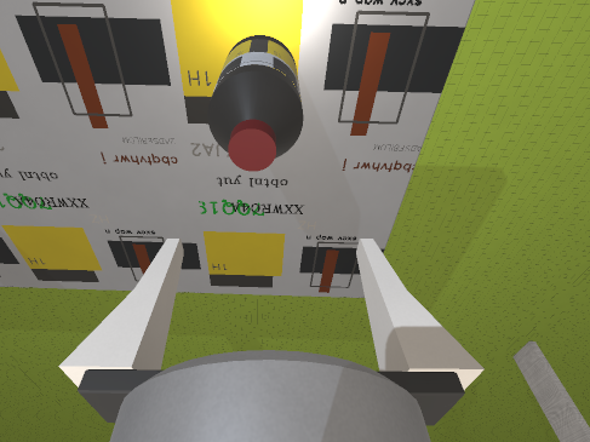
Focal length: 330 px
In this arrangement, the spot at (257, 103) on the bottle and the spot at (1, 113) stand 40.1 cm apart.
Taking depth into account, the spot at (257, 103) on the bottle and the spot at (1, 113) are 40.1 cm apart.
